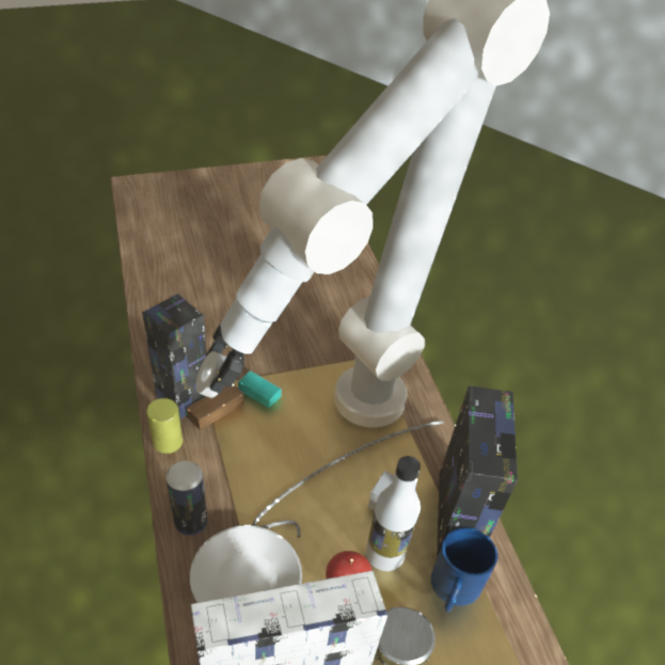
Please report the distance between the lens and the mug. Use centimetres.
108.2cm
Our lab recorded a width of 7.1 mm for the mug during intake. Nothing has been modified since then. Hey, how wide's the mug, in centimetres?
That 7.1 mm doesn't fit this picture. I'd estimate 7.1cm.
